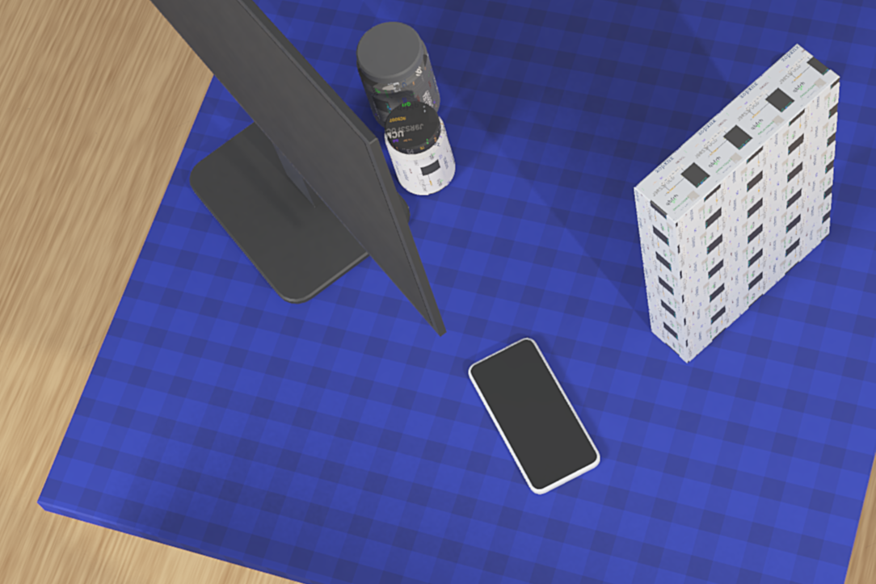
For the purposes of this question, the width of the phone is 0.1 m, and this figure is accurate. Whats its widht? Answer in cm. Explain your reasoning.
Physical size = 10.0 cm (your figure)
Answer: 10.0 cm
